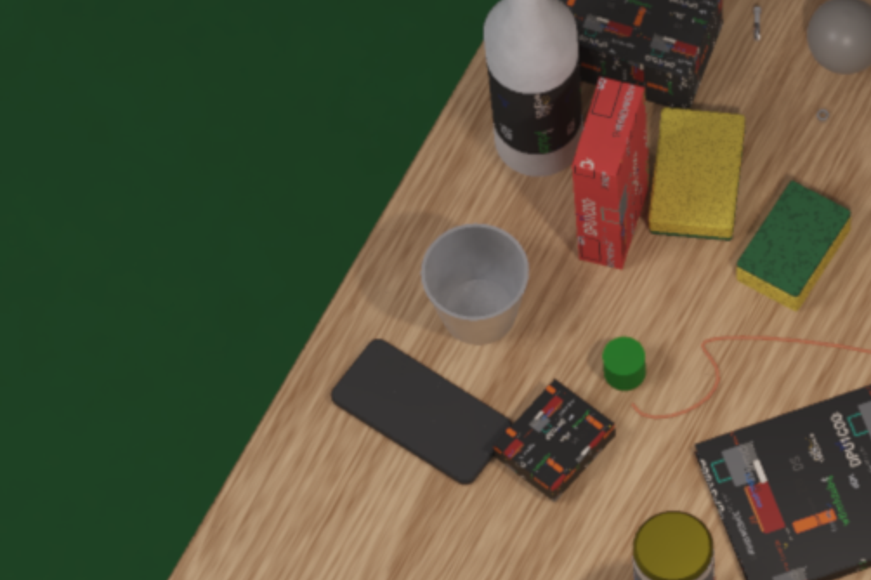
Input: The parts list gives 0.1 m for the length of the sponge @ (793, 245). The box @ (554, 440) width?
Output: around 0.08 m
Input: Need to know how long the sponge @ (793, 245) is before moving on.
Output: 0.1 m
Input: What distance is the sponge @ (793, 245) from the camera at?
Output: around 4.84 m
